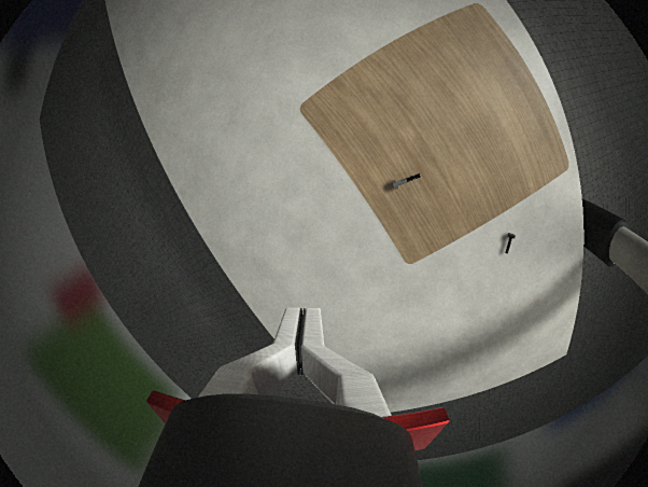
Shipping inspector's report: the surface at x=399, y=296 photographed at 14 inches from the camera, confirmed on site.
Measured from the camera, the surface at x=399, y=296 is 14 inches away.
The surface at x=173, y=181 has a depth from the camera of 14.4 inches.
